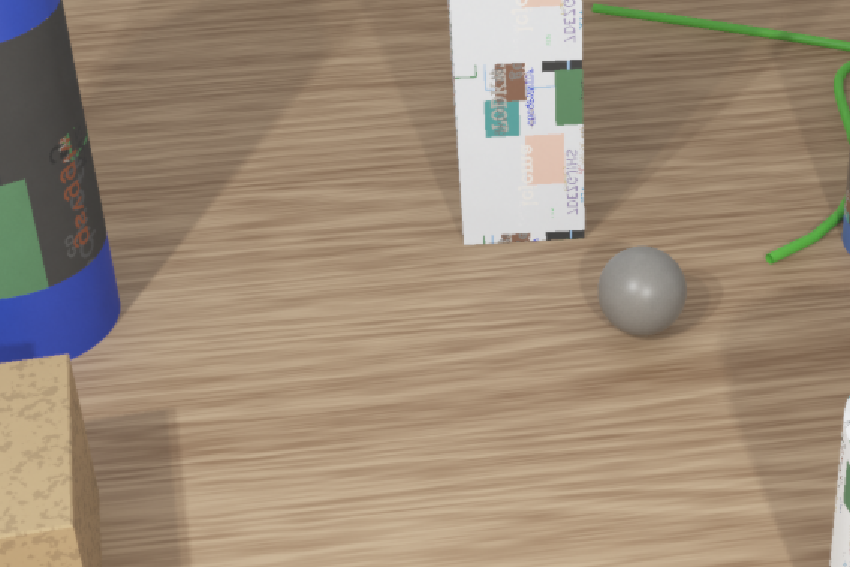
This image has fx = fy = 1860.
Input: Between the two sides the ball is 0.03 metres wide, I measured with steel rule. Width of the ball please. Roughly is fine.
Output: 0.03 metres
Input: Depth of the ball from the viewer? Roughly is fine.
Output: 0.63 metres
